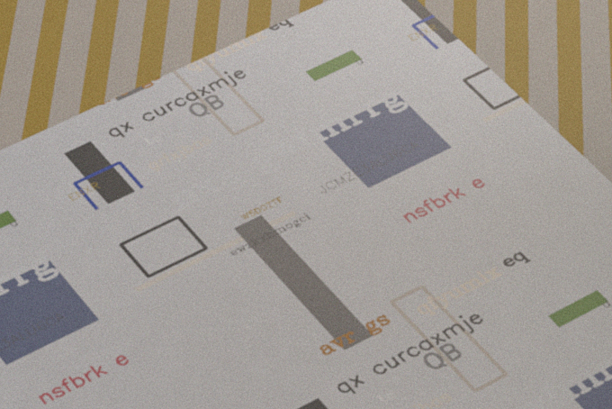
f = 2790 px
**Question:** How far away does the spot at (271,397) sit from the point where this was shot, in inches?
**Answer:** It's roughly 15.9 inches from the lens.

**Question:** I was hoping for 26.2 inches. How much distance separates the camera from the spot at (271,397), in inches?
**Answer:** Estimated at 15.9 inches.

